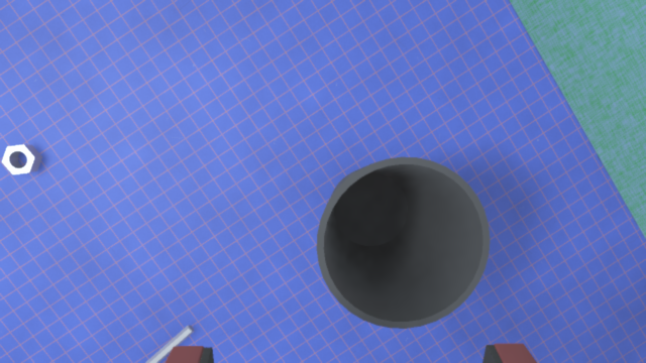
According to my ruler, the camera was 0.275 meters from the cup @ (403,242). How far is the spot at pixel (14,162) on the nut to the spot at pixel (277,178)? 0.158 meters
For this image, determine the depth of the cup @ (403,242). 0.275 meters
